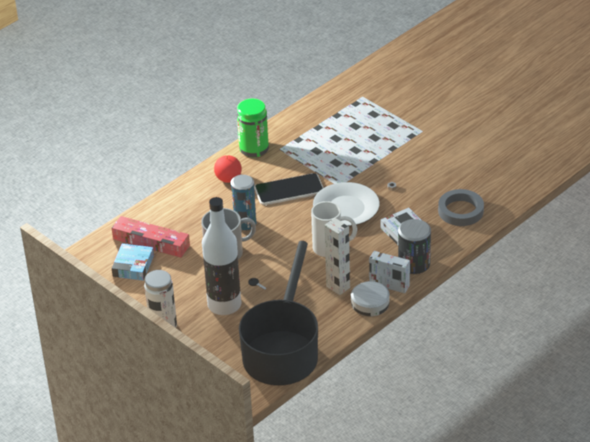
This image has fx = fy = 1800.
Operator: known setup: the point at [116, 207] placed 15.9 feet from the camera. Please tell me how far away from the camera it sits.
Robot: 15.9 feet
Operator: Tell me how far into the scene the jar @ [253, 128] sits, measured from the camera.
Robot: roughly 13.2 feet
